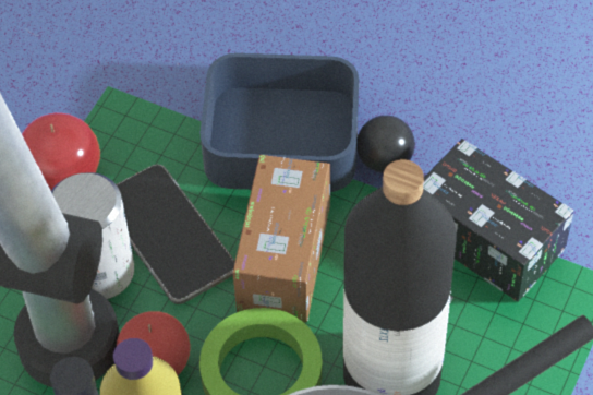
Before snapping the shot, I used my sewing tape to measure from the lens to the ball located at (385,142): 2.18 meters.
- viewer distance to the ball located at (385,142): 2.18 meters
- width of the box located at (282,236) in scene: 0.1 meters
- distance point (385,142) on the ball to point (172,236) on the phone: 0.3 meters
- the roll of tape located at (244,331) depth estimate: 2.08 meters
